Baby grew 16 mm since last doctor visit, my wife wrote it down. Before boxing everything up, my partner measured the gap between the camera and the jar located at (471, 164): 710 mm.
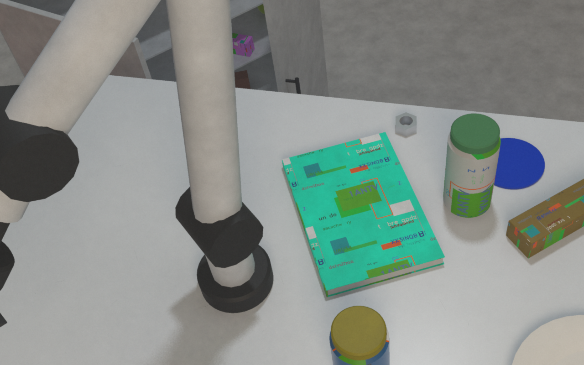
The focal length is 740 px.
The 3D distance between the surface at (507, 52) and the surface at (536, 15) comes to 168 mm.
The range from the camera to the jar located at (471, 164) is 710 mm.
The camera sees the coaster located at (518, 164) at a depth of 813 mm.
